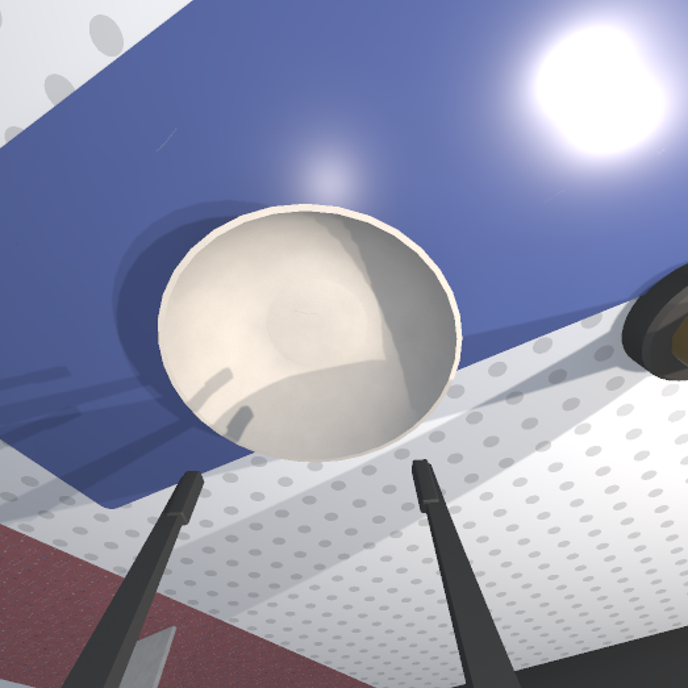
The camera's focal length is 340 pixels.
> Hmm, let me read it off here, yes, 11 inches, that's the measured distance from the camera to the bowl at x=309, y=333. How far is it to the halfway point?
5.5 inches.
